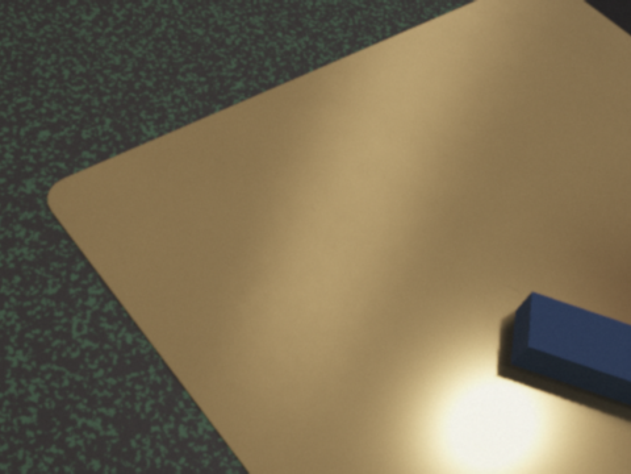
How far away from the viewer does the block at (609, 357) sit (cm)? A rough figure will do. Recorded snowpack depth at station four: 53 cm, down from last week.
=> 31
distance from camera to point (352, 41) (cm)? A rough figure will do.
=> 43
